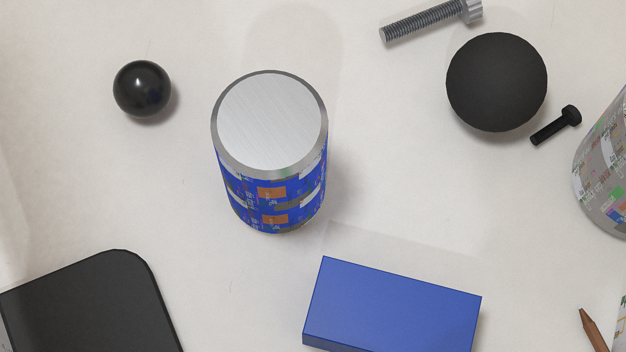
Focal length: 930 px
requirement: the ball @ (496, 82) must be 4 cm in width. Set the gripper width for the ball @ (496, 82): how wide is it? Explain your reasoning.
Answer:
Distance from the camera ≈ 60.9 cm
Endpoints: (449, 66), (544, 98)
Size in the image = sqrt((544 - 449)^2 + (98 - 66)^2) = 100 px
Physical size = distance from the camera * size in the image / focal length = 60.9 * 100 / 930 = 6.5 cm
